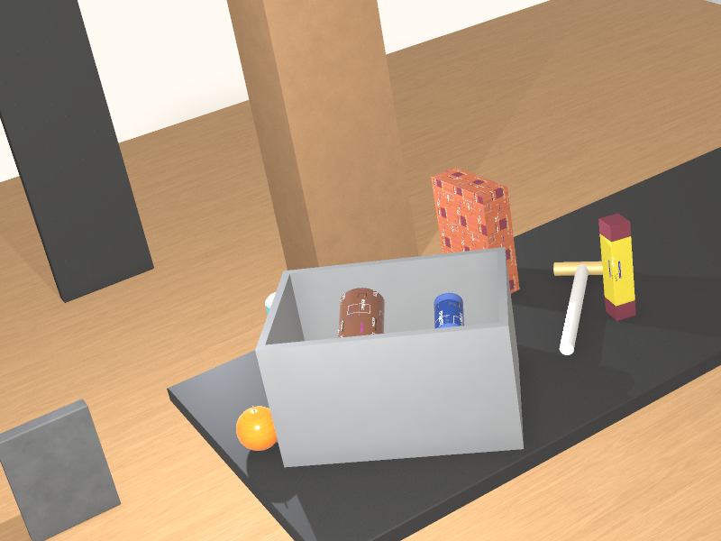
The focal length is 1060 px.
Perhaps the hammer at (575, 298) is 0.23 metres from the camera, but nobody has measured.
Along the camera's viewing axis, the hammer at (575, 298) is 1.97 metres out.
